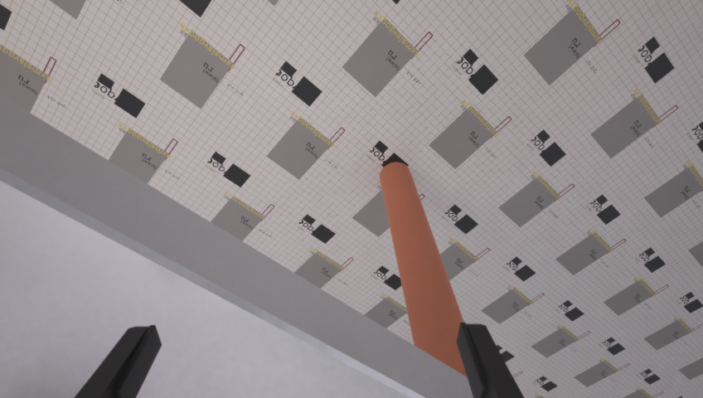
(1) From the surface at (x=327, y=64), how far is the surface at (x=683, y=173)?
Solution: ~108.6 centimeters
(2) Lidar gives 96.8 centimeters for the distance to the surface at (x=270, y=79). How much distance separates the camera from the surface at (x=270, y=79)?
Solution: It's 96.8 centimeters away.
